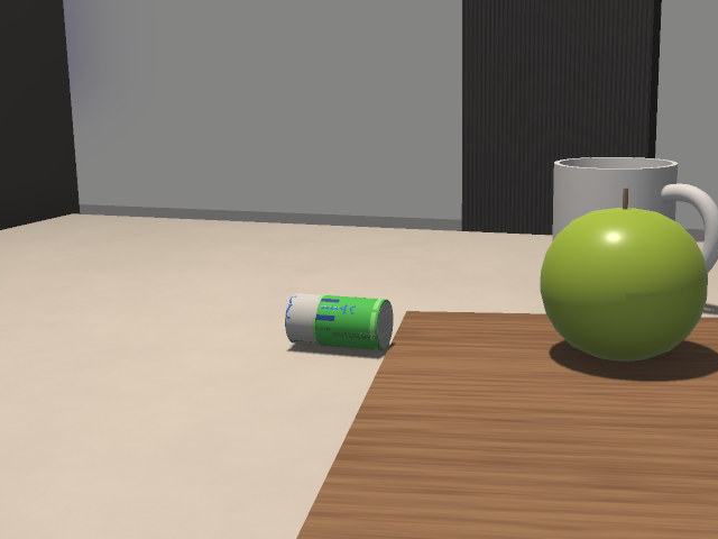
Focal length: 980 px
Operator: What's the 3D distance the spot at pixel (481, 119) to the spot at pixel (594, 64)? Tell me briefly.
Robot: Around 238 millimeters.
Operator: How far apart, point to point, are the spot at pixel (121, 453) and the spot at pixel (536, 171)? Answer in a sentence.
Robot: It comes to 1611 millimeters.
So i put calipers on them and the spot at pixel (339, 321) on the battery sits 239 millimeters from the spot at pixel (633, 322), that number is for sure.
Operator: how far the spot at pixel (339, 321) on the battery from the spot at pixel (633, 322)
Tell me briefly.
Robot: From what you told me, 239 millimeters.
